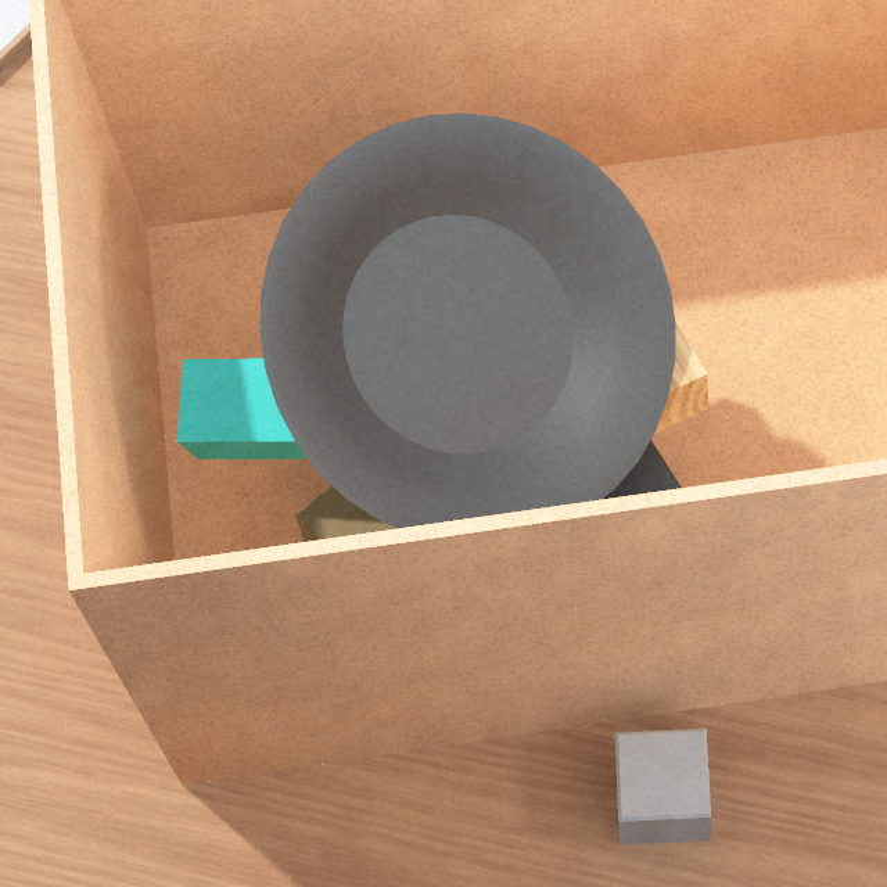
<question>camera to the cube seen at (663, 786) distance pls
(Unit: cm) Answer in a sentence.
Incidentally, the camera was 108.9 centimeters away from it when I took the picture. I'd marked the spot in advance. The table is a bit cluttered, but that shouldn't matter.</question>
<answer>You said it's 108.9cm.</answer>
